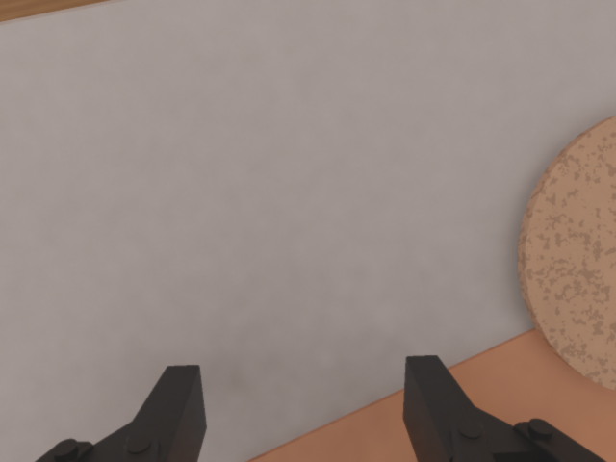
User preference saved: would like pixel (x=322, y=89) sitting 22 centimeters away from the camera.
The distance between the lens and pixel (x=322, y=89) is 13 centimeters.
